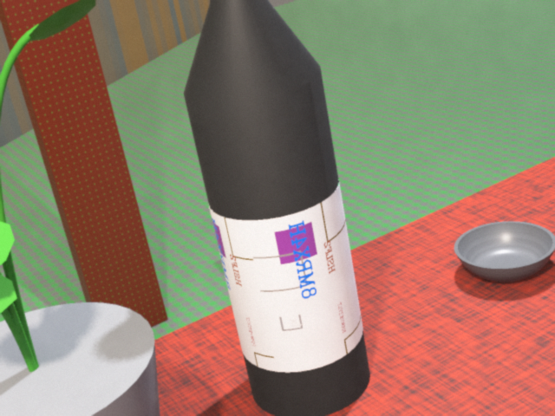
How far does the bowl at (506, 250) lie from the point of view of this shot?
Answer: 78.9 centimeters
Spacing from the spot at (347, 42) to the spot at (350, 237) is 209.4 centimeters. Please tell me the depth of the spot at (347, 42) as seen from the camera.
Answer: 449.2 centimeters
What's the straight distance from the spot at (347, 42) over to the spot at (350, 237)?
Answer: 209.4 centimeters
